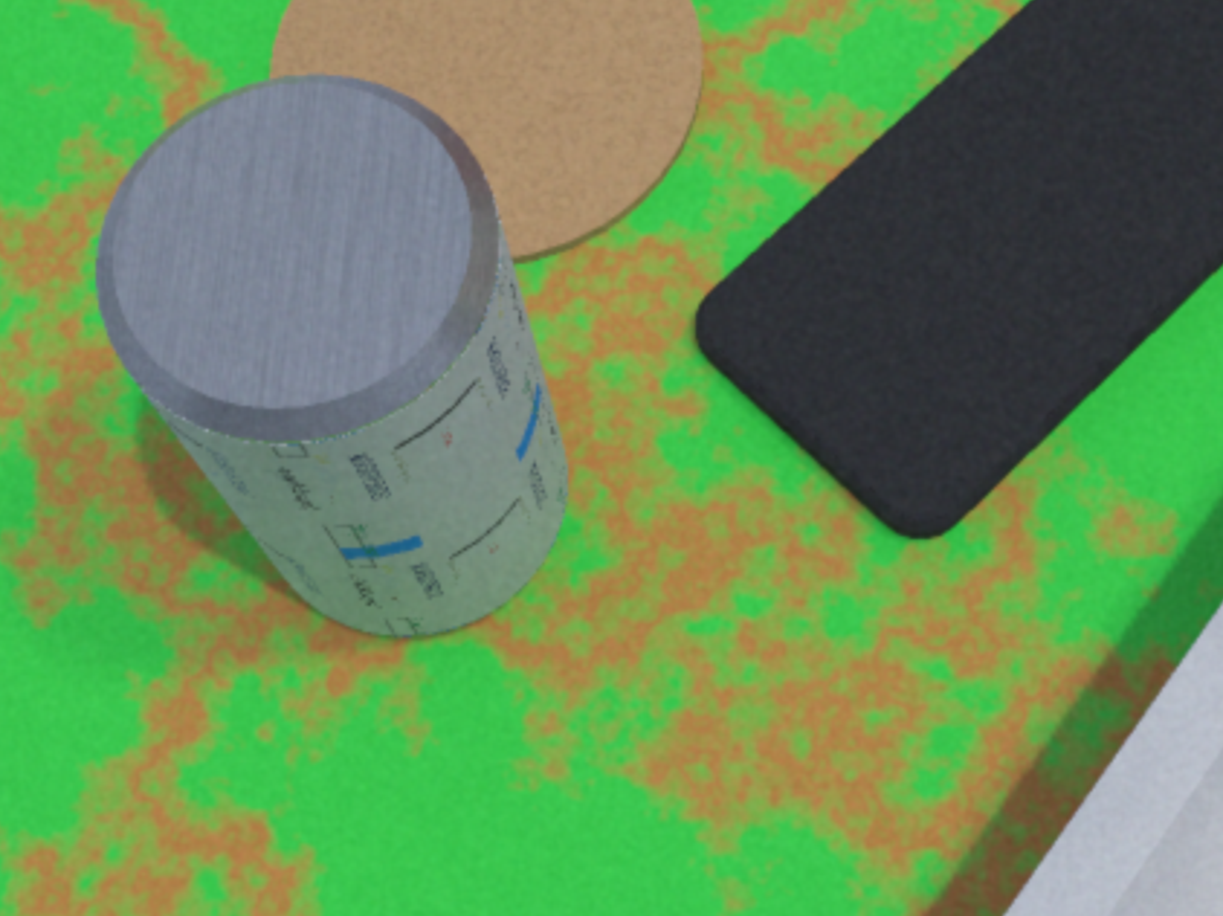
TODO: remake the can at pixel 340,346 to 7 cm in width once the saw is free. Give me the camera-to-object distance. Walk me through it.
Physical size: about 6.4 cm
Edge pixels: (201, 468), (503, 238)
Size in the image = sqrt((503 - 201)^2 + (468 - 238)^2) = 380 px
Focal length: about 2080 px
Distance from the camera = focal length * physical size / size in the image = 2080 * 6.4 / 380 = 35.0 cm
